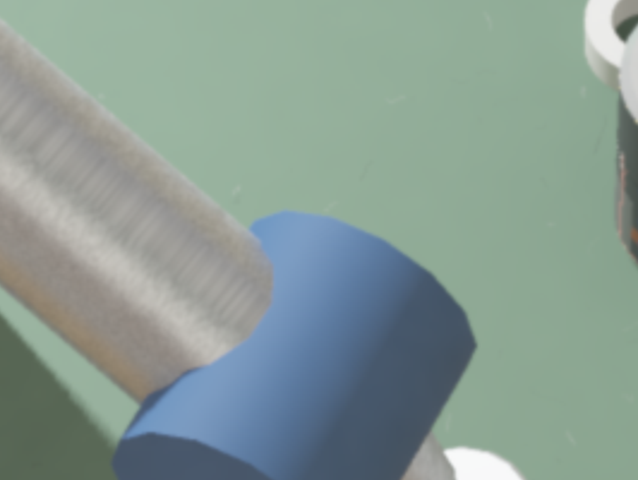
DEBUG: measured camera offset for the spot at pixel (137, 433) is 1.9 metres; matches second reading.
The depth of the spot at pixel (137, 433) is 1.9 metres.
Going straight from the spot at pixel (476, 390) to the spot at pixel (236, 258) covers 0.62 metres.
